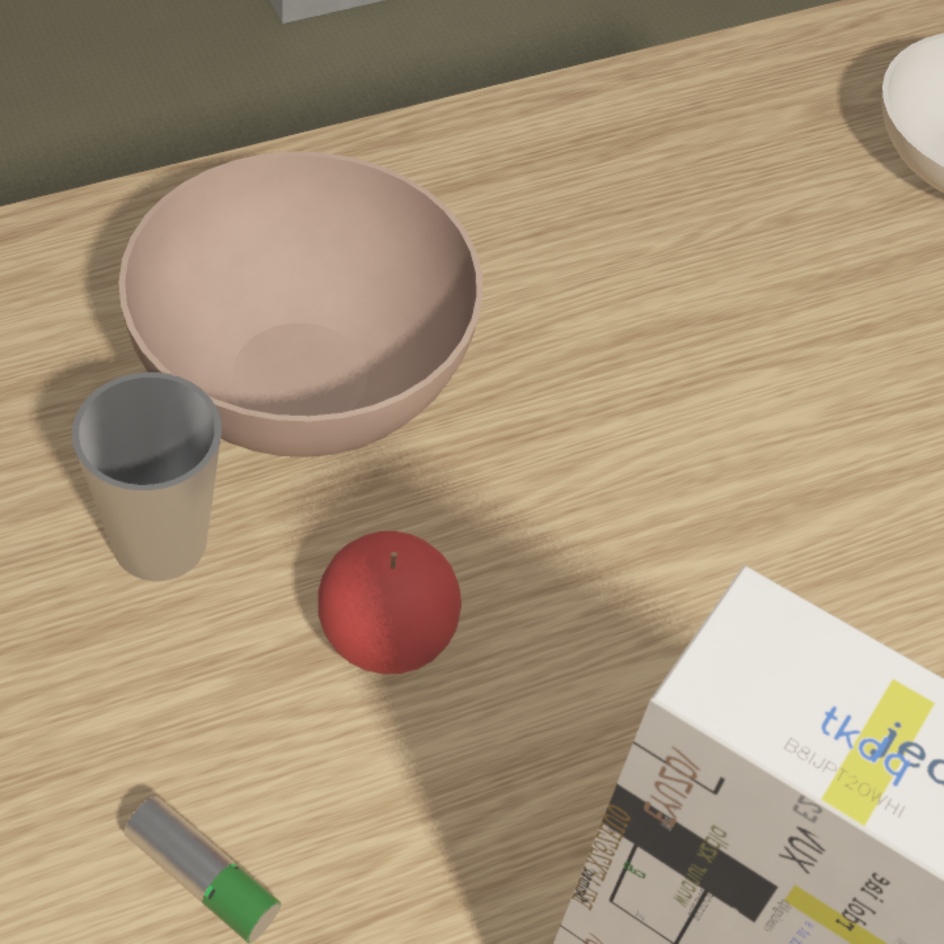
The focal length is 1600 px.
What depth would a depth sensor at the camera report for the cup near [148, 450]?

approx. 74.7 centimeters

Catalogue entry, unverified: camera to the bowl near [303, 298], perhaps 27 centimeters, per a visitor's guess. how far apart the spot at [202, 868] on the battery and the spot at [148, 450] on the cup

approx. 20 centimeters

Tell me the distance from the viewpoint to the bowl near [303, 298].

approx. 84.9 centimeters

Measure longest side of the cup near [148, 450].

approx. 10 centimeters

